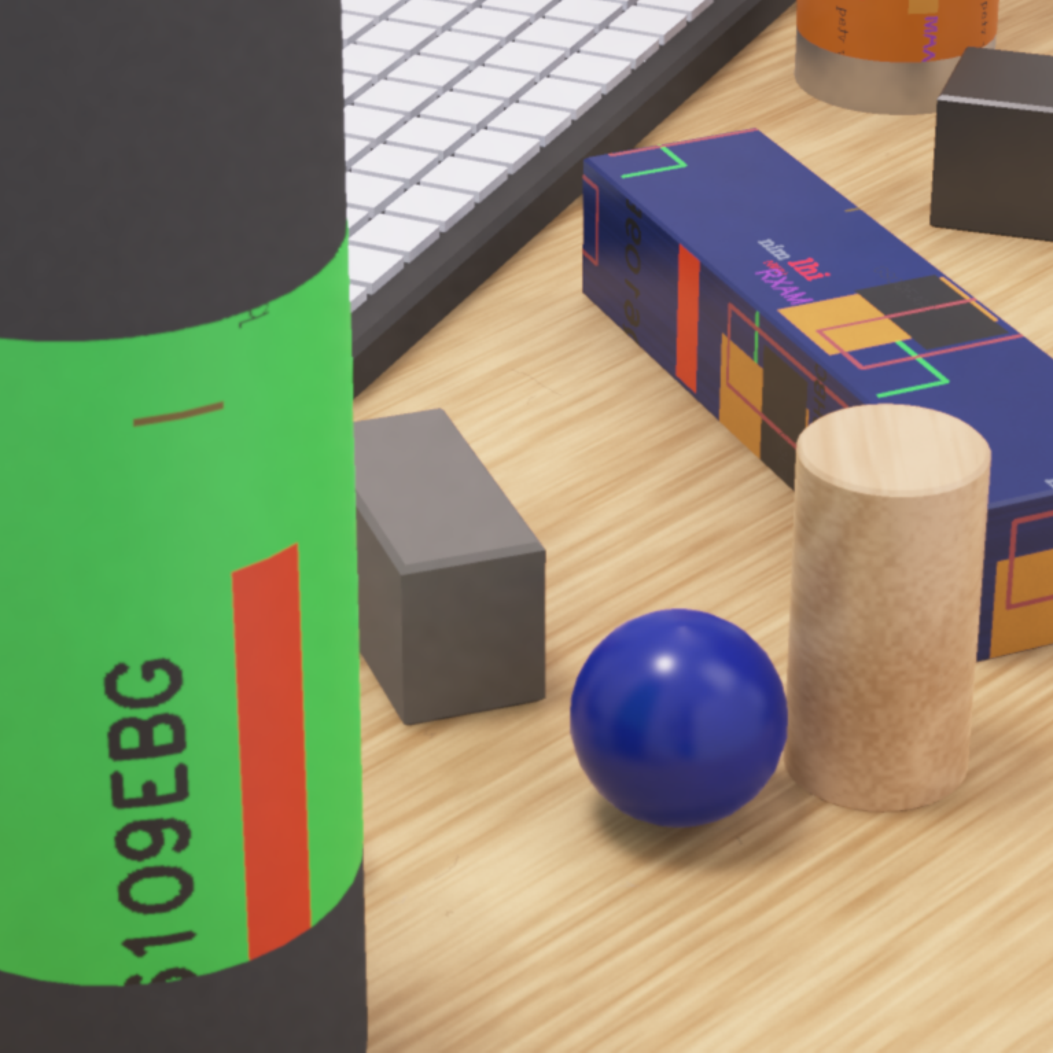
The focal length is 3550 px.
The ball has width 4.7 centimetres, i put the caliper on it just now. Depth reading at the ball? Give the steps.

True size = 4.7 cm (as stated)
Edges: (570, 718), (787, 718)
Size in pixels = 787 - 570 = 217 px
Depth = focal length * true size / size in pixels = 3550 * 4.7 / 217 = 76.9 cm
